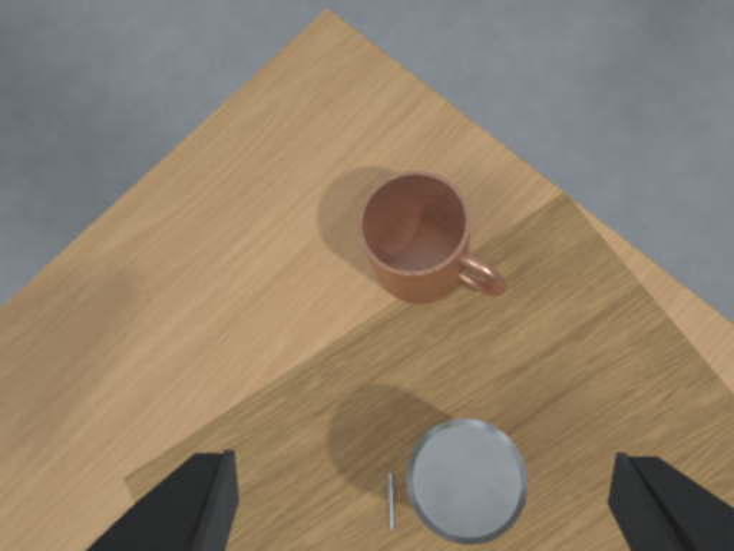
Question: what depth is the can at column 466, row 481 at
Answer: 13.4 inches.

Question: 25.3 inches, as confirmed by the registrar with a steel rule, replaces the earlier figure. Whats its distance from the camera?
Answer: 25.3 inches.

